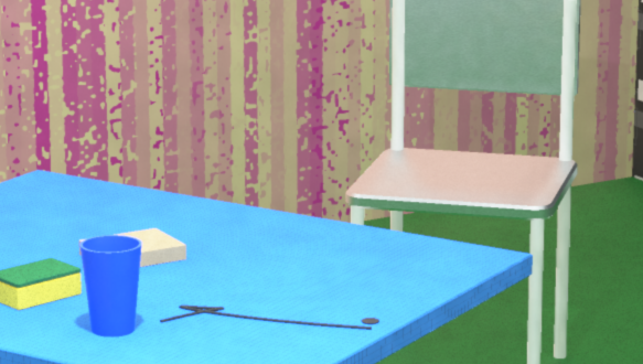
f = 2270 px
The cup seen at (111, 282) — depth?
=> 268 cm
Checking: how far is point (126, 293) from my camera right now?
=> 270 cm
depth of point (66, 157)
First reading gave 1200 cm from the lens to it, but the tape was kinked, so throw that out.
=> 570 cm
